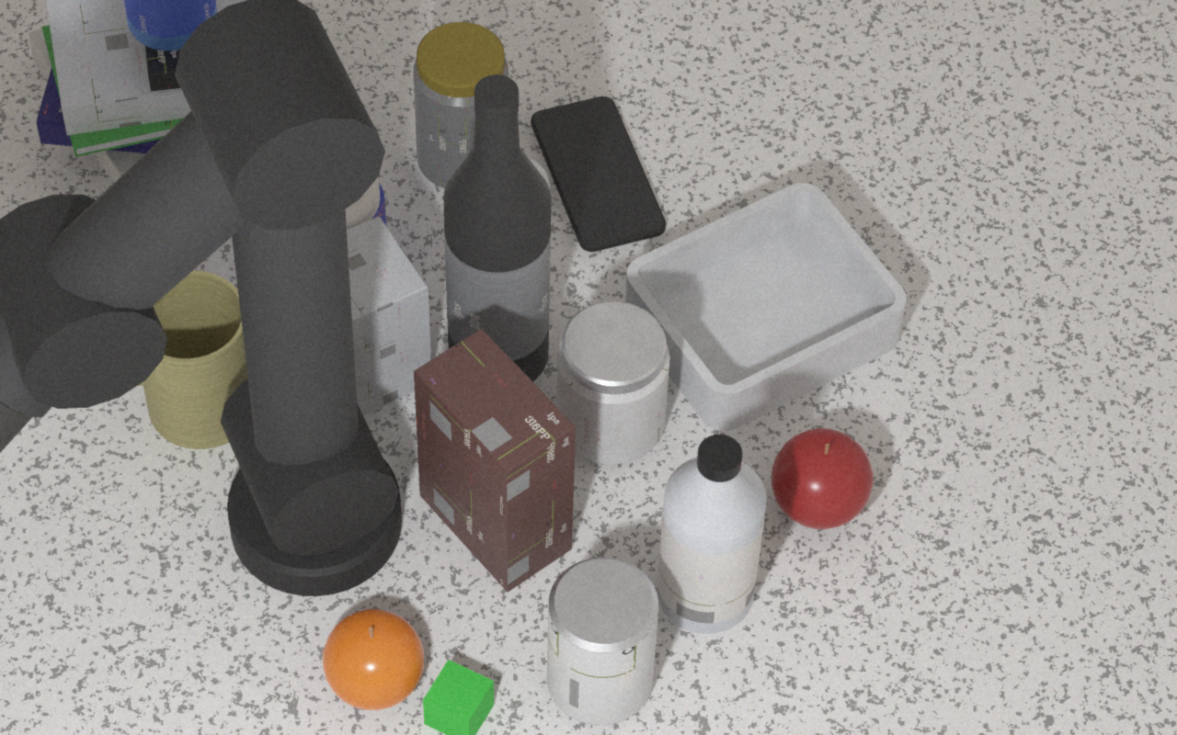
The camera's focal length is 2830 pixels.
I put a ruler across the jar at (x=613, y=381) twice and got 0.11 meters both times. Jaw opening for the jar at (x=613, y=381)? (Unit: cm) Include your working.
True size ≈ 11.0 cm (your figure)
So the width is 11.0 cm.
